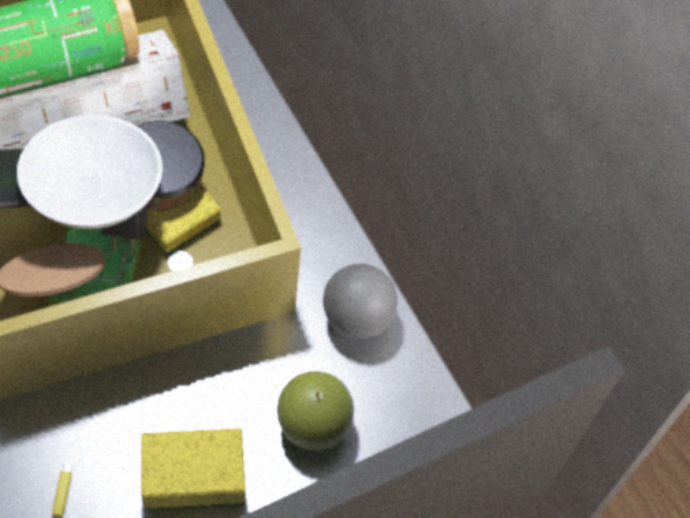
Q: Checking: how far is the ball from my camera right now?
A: 1077 mm
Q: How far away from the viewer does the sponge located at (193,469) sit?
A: 1020 mm
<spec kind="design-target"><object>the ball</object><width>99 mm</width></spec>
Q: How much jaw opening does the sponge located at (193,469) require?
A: 87 mm
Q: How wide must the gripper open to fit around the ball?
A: 67 mm
